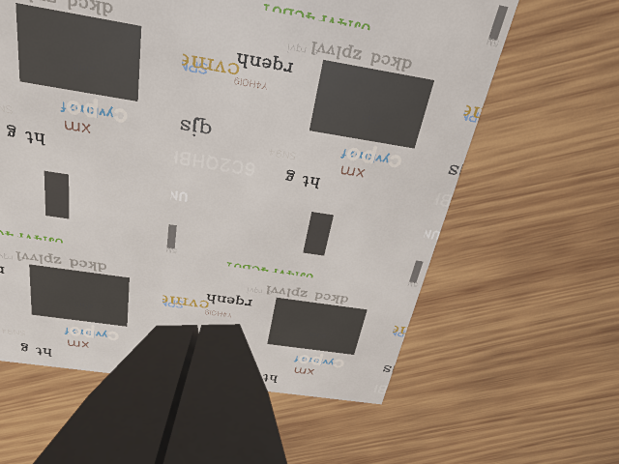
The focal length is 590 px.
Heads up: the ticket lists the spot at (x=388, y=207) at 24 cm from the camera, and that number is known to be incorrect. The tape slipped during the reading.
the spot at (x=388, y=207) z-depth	25 cm
